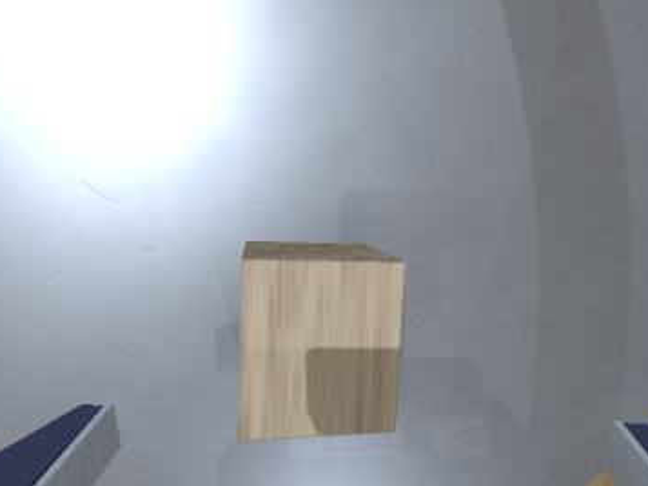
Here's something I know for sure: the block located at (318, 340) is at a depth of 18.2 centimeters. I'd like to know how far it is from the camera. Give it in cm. 18.2 cm.
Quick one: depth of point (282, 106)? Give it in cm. 24.5 cm.
